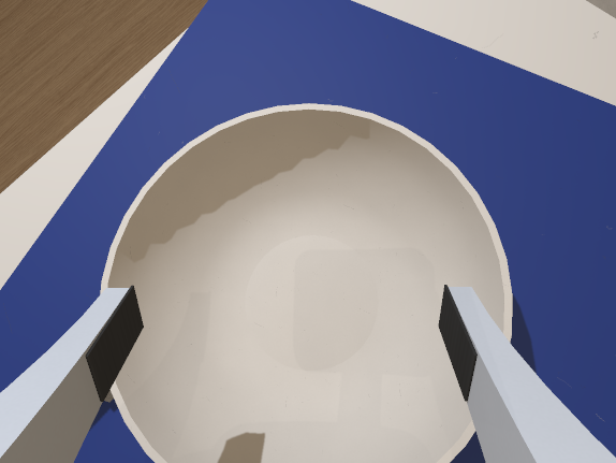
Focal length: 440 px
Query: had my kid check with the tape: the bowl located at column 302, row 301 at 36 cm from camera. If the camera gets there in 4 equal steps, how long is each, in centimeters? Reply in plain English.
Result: That would be 9 centimetres.
